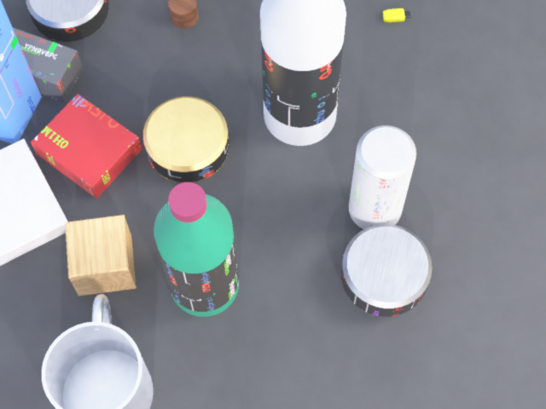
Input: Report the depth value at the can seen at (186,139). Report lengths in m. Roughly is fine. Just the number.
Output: 1.06
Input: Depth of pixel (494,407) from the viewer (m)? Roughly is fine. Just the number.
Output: 0.99
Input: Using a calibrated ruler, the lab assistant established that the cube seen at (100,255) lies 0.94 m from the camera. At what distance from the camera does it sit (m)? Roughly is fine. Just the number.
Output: 0.94
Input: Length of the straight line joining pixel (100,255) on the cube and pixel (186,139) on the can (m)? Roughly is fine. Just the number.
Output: 0.14
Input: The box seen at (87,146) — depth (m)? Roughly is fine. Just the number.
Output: 1.01
